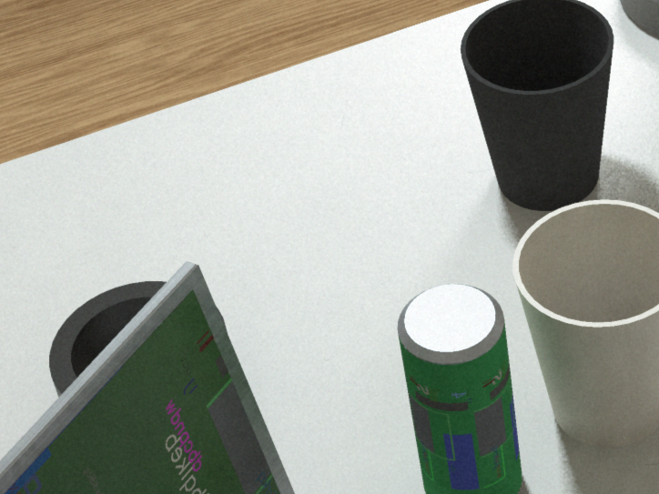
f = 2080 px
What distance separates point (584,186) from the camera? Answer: Roughly 1252 mm.
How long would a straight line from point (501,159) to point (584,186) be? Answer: Roughly 56 mm.
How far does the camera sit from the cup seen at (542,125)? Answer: Roughly 1194 mm.
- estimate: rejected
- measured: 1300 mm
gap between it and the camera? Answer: 1300 mm.
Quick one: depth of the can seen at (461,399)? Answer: Roughly 1121 mm.
